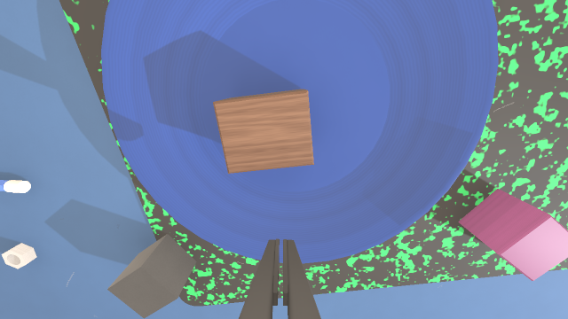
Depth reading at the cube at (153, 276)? 14.3 cm
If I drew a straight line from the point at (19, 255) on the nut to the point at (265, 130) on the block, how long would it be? 22.7 cm
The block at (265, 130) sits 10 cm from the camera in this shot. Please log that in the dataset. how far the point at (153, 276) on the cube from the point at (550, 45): 26.3 cm
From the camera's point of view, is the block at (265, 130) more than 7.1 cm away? yep
